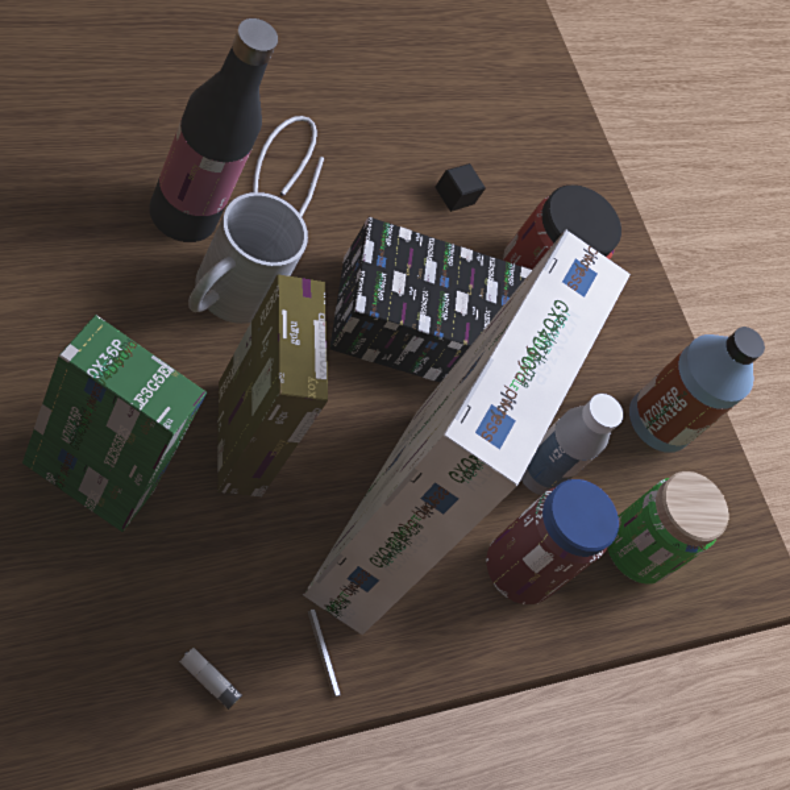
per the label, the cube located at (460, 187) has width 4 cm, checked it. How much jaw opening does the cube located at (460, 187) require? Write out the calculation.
True span = 4.0 cm, as given
So the width is 4.0 cm.
